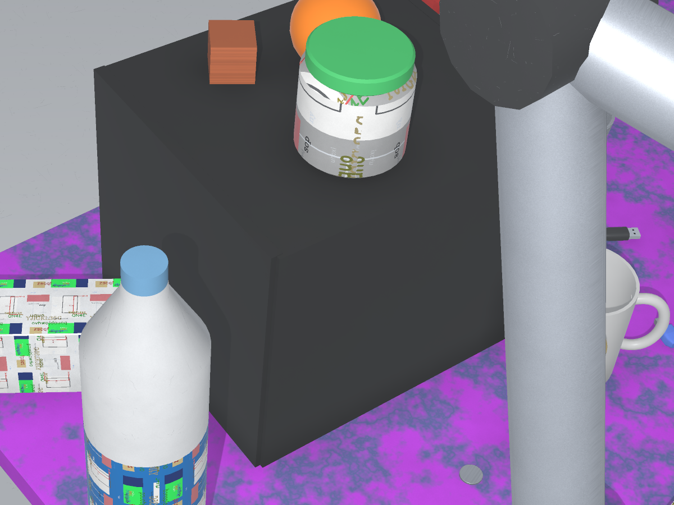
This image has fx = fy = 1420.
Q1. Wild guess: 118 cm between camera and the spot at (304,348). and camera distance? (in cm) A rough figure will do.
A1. Approximately 110 cm

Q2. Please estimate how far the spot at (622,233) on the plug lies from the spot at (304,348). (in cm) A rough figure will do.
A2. Approximately 44 cm

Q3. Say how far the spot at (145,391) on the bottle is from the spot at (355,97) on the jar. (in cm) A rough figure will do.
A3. Approximately 26 cm

